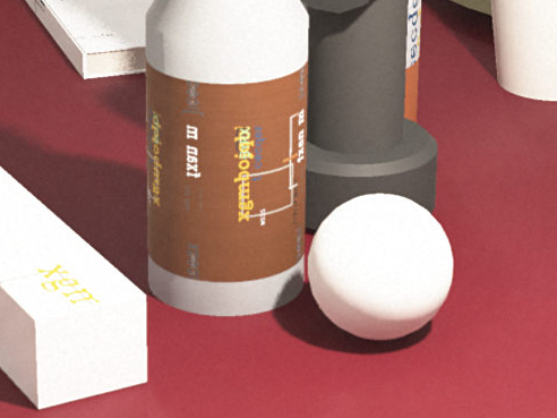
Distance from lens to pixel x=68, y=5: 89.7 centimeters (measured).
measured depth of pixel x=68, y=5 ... 89.7 centimeters.
